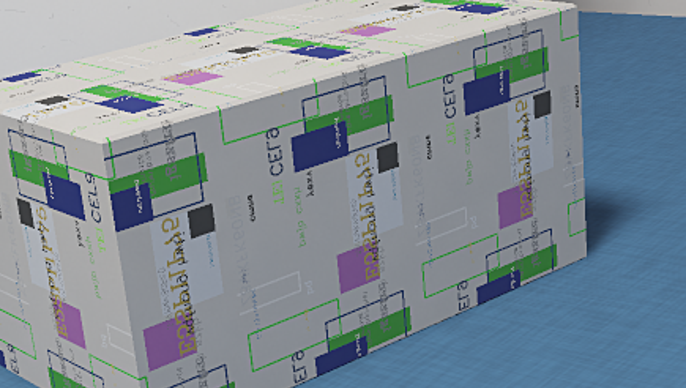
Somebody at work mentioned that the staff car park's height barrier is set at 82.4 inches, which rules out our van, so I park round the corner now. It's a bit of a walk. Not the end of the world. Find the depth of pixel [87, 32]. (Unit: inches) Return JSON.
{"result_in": 17.2}
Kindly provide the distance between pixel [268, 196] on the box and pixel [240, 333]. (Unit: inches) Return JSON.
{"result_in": 1.2}
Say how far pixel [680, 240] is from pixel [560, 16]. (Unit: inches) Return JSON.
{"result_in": 2.8}
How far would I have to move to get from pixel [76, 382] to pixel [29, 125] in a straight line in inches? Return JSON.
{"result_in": 2.2}
